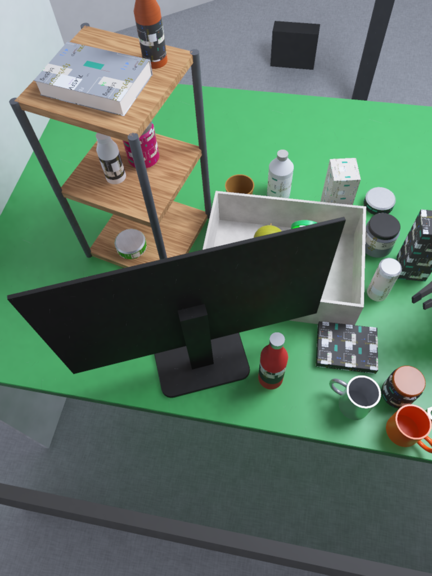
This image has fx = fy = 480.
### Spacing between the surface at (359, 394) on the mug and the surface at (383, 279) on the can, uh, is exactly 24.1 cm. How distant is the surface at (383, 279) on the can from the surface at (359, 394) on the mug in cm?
24.1

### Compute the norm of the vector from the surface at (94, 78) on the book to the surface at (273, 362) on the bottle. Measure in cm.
56

